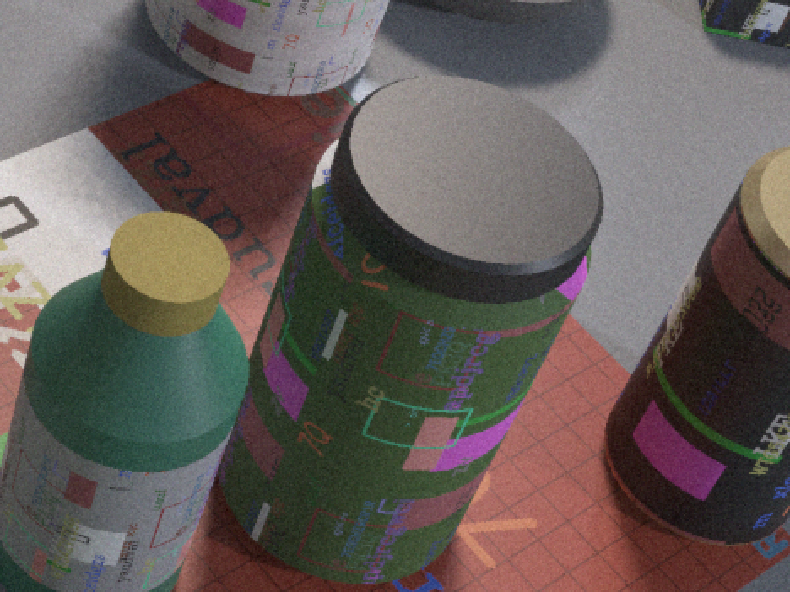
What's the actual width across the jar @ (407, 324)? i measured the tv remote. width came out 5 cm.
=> 7.4 cm
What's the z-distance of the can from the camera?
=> 60.8 cm
